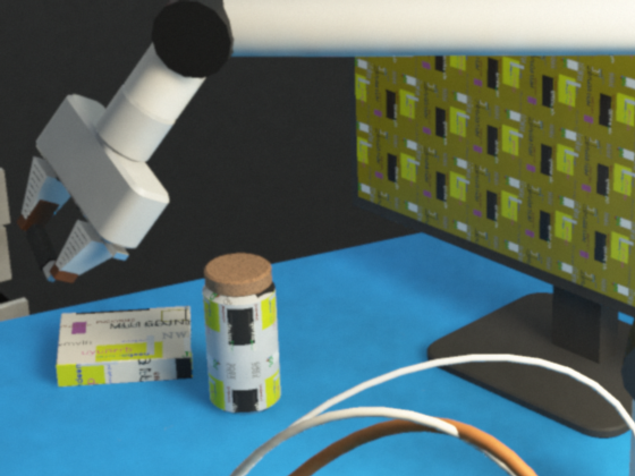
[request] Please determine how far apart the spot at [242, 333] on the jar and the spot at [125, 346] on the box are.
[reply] 0.16 m.
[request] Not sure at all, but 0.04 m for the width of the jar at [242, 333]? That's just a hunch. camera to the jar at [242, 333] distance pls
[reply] 1.65 m.
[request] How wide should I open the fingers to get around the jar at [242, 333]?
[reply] 0.06 m.
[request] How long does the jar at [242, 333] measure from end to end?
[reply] 0.14 m.
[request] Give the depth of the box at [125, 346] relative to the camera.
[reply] 1.75 m.
